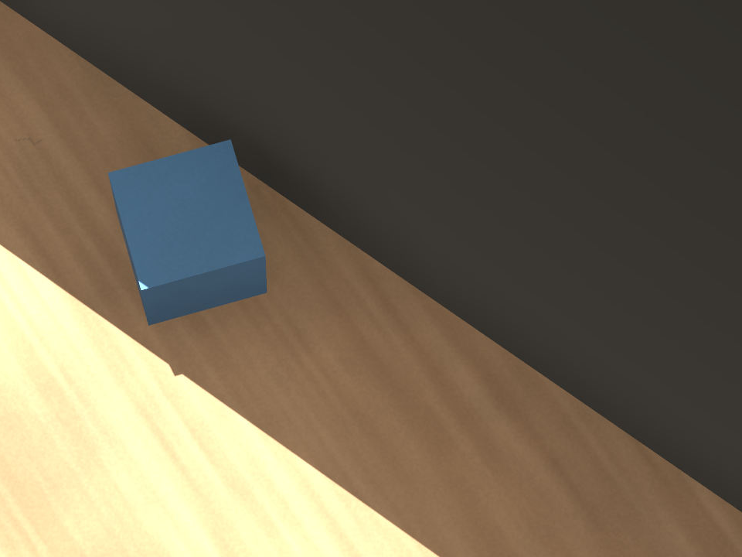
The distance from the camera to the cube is 527 mm.
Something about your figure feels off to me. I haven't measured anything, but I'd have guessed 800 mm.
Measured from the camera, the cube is 527 mm away.
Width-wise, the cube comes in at 28 mm.
